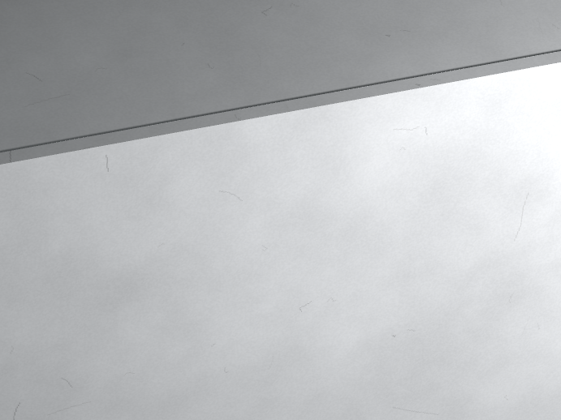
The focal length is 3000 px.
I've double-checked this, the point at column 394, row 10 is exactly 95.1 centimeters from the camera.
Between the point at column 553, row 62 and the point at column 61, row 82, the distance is 15.3 centimeters.
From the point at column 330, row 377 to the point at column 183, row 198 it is 10.7 centimeters.
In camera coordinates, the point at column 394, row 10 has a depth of 95.1 centimeters.
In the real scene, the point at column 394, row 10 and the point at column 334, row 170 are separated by 5.8 centimeters, point to point.
